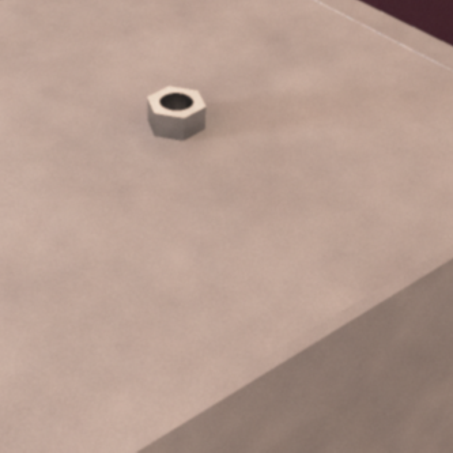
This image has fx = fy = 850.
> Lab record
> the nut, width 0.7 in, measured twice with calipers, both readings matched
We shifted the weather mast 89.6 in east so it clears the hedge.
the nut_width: 0.7 in
